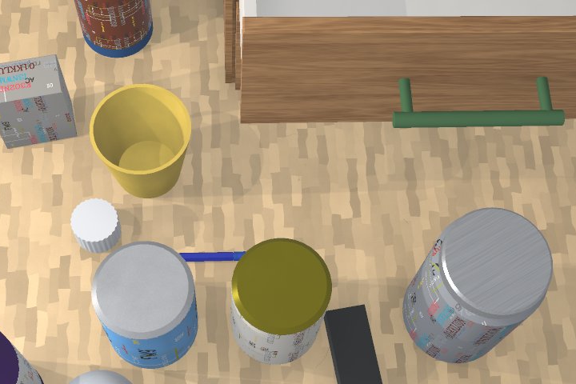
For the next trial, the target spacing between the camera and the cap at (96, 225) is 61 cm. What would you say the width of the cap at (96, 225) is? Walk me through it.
Distance ≈ 78.5 cm
Endpoints: (73, 232), (118, 219)
Apparent size = √((118 − 73)² + (232 − 219)²) = 47 px
Focal length ≈ 950 px
Actual size = distance × apparent size ÷ focal length = 78.5 × 47 ÷ 950 = 3.9 cm
